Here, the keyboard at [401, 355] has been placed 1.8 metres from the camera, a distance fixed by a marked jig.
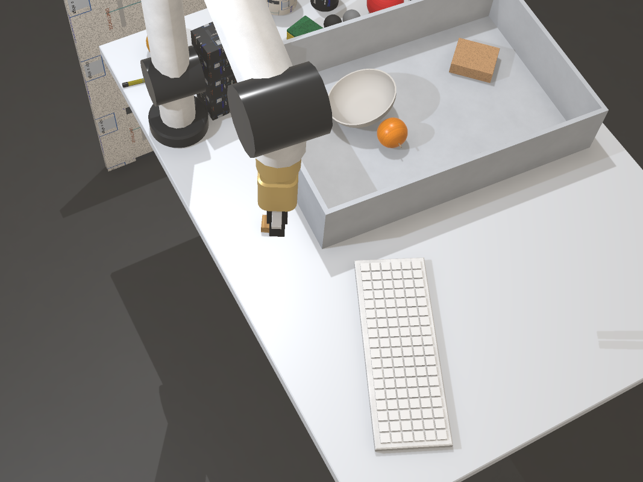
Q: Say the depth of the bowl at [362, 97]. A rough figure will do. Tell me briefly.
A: 2.1 metres from the camera.
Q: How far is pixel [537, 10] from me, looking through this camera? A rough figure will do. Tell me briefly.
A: 3.4 metres.
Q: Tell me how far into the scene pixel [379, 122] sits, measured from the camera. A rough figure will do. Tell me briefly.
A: 2.1 metres from the camera.
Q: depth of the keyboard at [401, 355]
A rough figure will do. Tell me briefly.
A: 1.8 metres.
